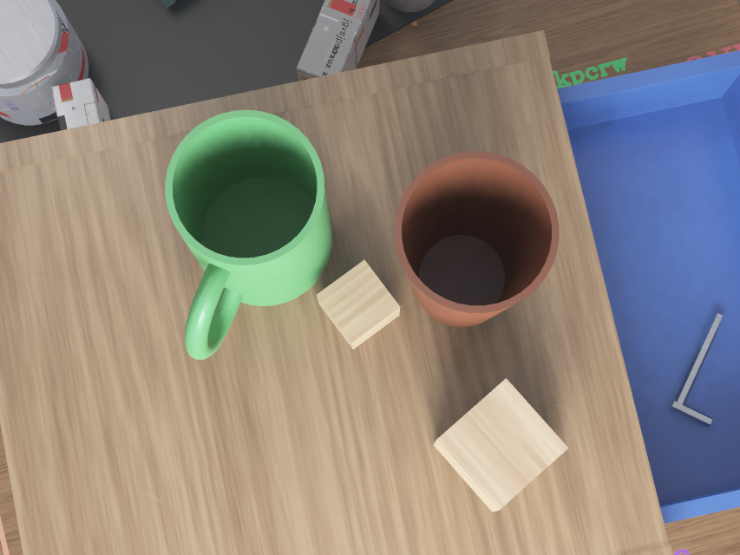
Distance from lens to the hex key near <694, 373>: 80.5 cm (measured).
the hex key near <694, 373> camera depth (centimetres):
80.5
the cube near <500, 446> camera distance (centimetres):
67.5
